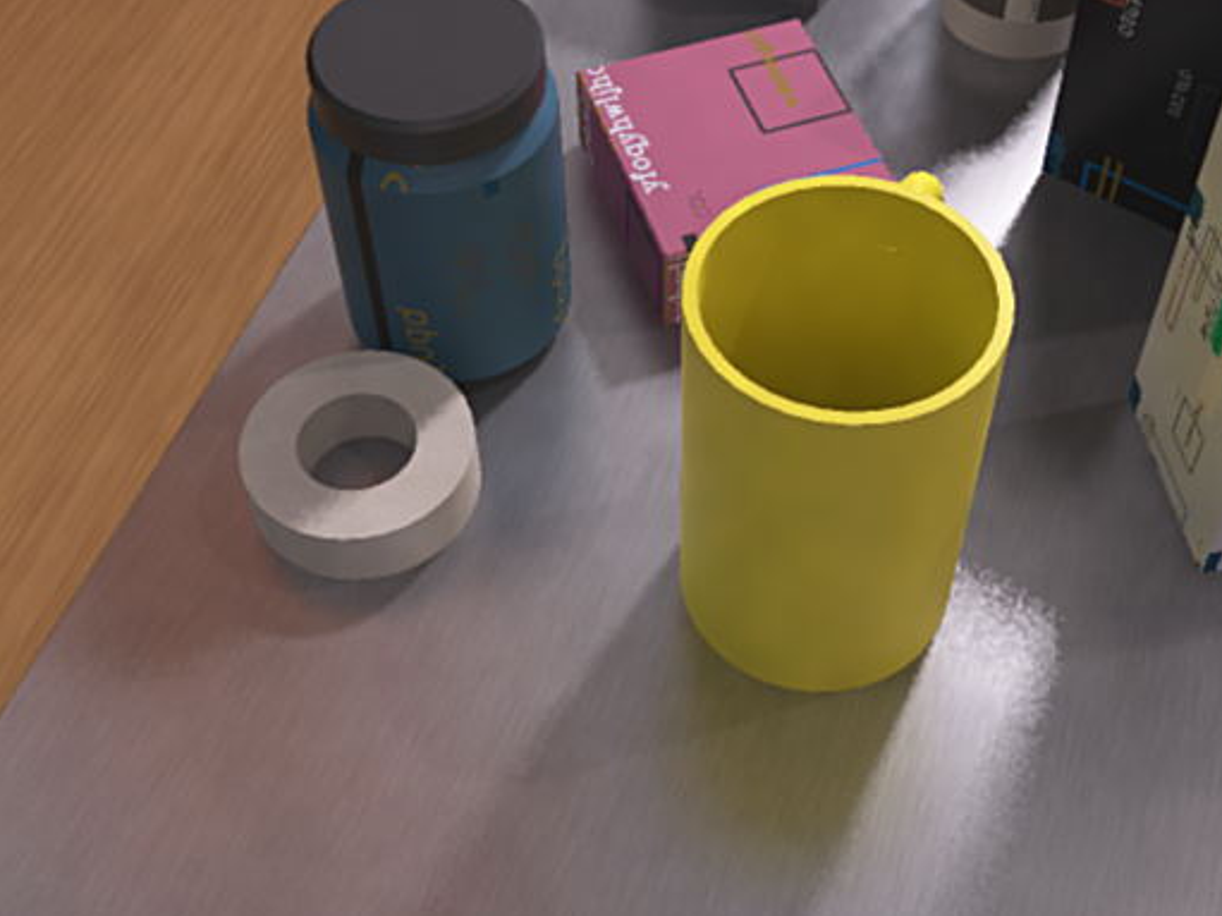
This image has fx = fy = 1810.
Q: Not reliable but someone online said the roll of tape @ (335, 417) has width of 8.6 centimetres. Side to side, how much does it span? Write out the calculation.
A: Depth ≈ 47.1 cm
Endpoints: (249, 499), (473, 430)
Size in the image = sqrt((473 - 249)^2 + (499 - 430)^2) = 234 px
True size = depth * size in the image / focal length = 47.1 * 234 / 1810 = 6.1 cm
